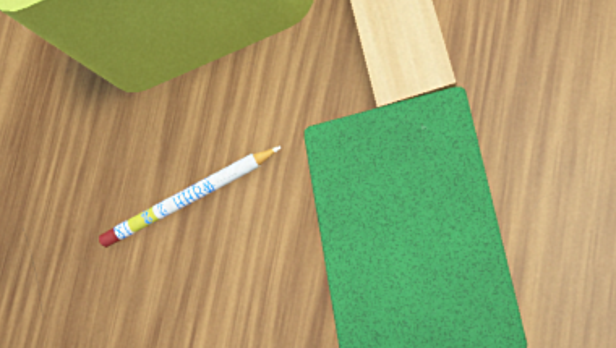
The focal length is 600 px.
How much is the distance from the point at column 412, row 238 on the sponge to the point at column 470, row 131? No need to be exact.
0.05 metres
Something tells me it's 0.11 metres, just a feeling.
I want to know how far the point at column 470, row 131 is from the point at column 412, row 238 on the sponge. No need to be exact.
0.05 metres
